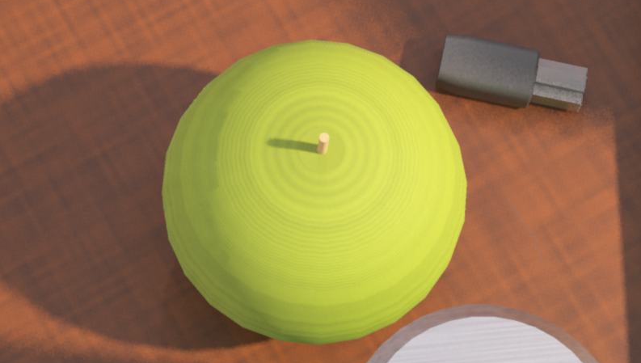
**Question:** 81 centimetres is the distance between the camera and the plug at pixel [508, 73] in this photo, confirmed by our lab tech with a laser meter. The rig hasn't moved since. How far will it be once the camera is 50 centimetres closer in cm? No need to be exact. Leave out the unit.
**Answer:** 31

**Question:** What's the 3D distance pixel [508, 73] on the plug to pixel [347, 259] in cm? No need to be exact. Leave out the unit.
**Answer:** 13

